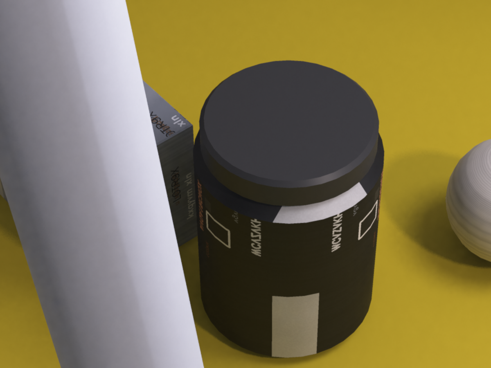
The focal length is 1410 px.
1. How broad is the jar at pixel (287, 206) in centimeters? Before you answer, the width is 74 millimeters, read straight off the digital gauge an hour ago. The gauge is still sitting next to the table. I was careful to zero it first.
7.4
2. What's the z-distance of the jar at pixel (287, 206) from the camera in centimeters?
53.8
